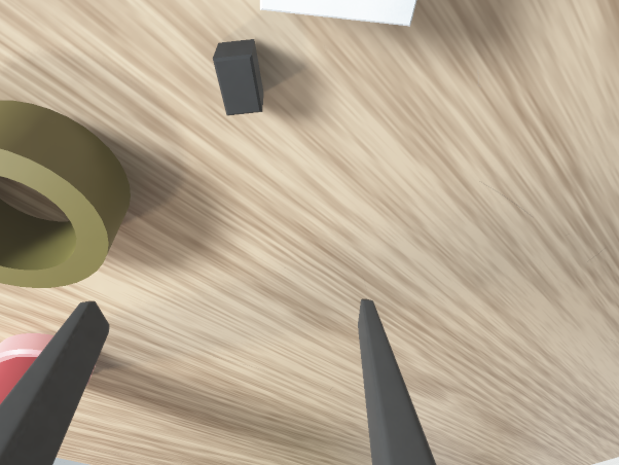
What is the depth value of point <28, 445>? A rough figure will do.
0.1 meters
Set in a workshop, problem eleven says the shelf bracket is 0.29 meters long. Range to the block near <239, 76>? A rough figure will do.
0.2 meters
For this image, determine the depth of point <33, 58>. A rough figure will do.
0.21 meters
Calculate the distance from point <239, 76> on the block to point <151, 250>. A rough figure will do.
0.18 meters
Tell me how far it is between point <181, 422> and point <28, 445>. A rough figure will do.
0.49 meters
